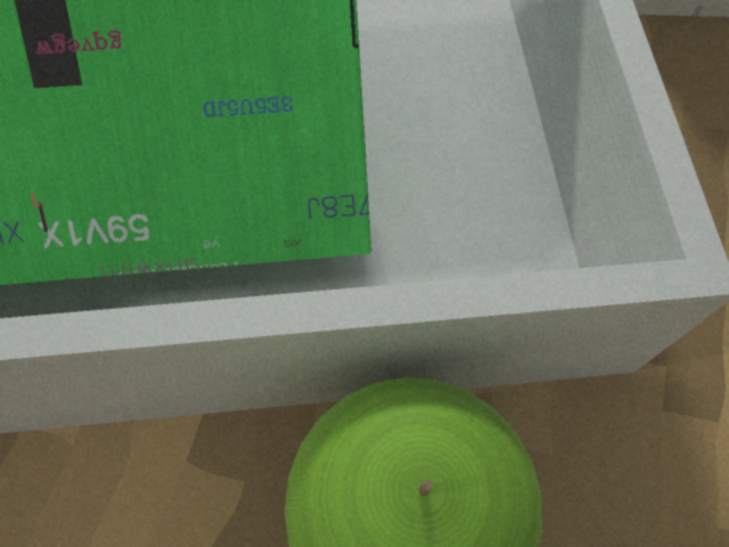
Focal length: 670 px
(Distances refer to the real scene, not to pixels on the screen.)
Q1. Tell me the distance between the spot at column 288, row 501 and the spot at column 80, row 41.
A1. 14.1 cm

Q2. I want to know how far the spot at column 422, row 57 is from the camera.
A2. 30.7 cm

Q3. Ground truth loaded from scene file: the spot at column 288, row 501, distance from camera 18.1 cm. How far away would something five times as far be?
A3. 90.5 cm

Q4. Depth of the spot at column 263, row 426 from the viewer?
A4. 23.3 cm

